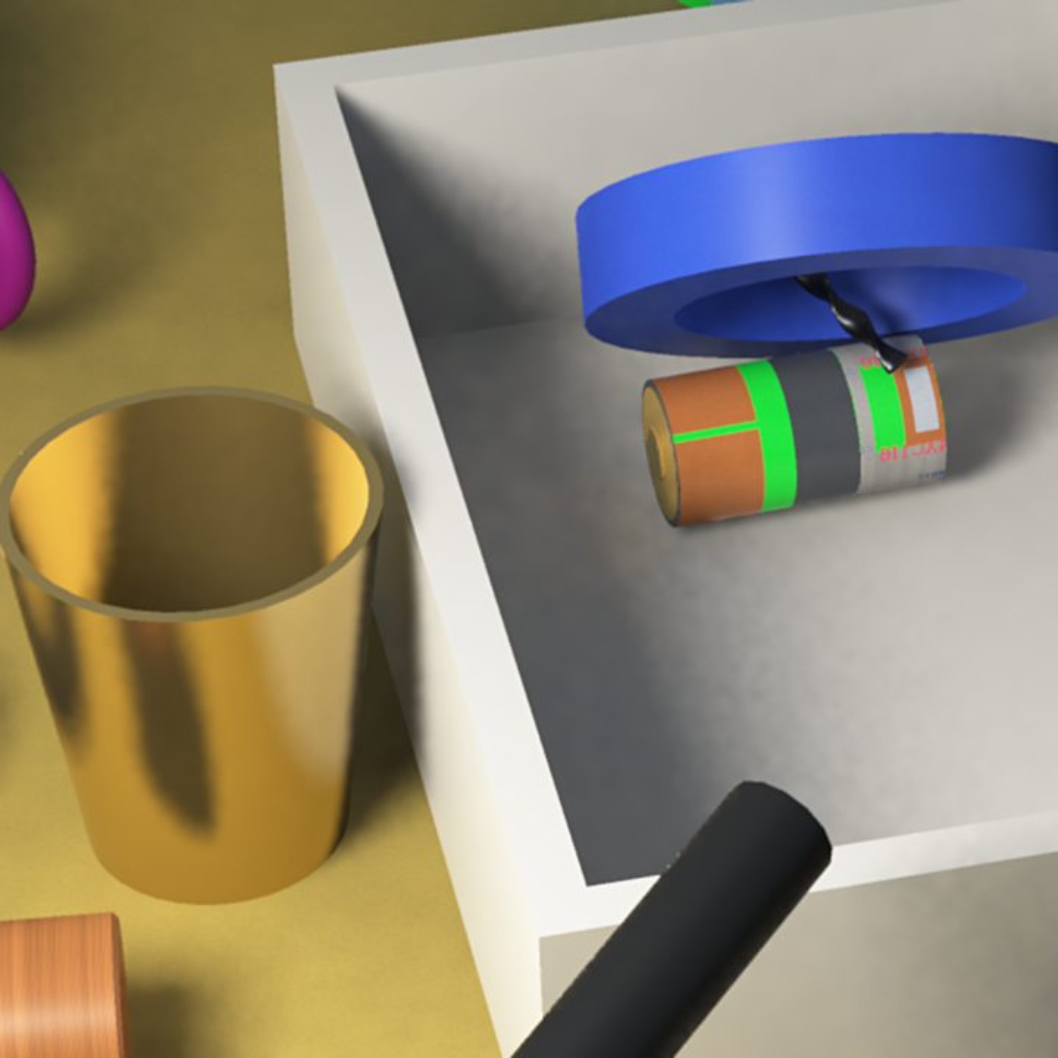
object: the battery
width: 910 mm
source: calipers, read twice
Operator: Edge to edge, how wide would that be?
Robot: That 910 mm doesn't fit this picture. I'd estimate 32 mm.
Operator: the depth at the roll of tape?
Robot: 1209 mm
